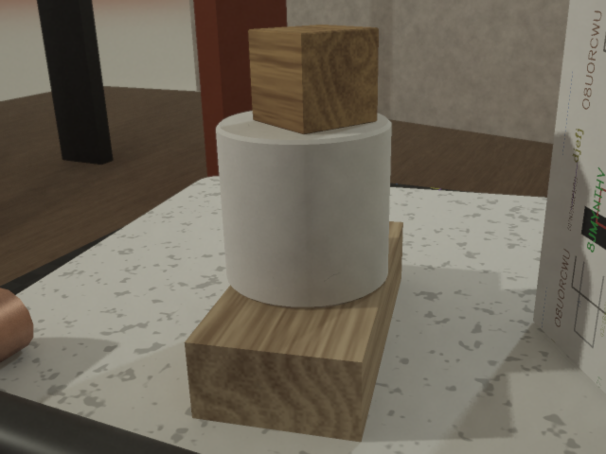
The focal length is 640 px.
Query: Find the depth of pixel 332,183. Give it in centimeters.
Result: Roughly 21 cm
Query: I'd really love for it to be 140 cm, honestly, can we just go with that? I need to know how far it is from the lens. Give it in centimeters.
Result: Roughly 21 cm
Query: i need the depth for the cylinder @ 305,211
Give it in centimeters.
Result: Roughly 21.2 cm
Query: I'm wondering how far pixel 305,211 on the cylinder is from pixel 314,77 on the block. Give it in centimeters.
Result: Roughly 4.3 cm
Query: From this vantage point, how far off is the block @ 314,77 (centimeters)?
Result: Roughly 20.7 cm
